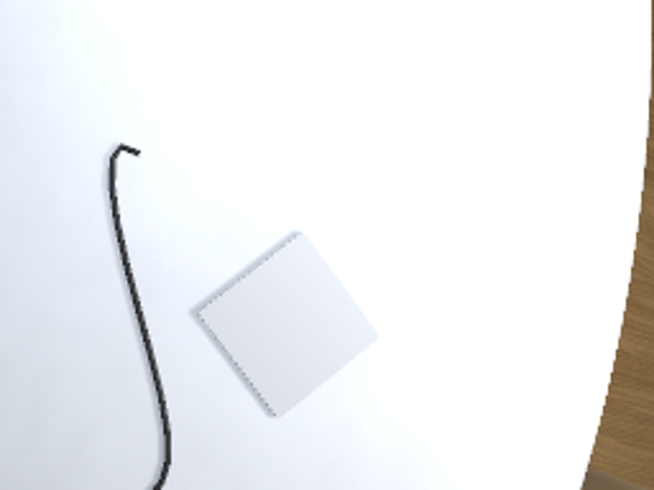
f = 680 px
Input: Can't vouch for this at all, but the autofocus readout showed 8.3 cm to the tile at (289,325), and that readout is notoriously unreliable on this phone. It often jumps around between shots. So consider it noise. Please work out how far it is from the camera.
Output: 42.3 cm.
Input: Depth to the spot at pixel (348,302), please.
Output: 43.4 cm.
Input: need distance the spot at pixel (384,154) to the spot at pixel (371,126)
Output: 2 cm.
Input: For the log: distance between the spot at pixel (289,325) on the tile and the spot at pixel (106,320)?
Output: 11.4 cm.
